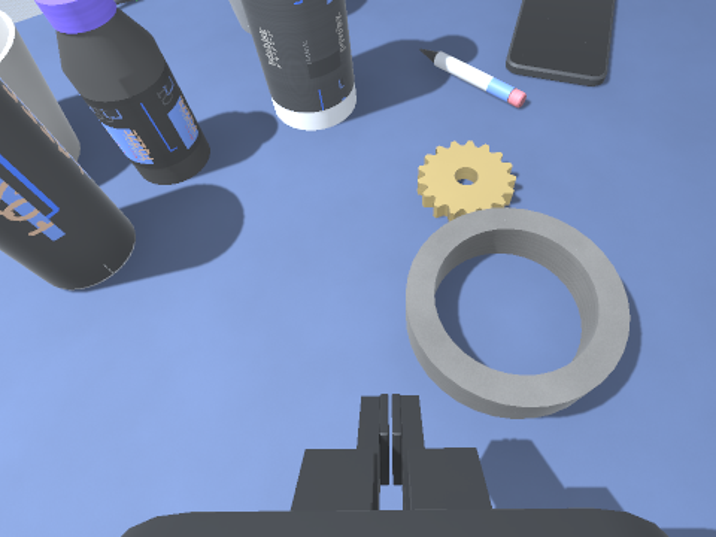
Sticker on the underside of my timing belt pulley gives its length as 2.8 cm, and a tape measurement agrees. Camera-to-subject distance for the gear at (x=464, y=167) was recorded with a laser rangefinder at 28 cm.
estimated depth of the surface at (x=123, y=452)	22.5 cm
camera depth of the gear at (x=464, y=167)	28 cm
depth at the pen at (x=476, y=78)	32.3 cm
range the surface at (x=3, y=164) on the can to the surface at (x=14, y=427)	13 cm
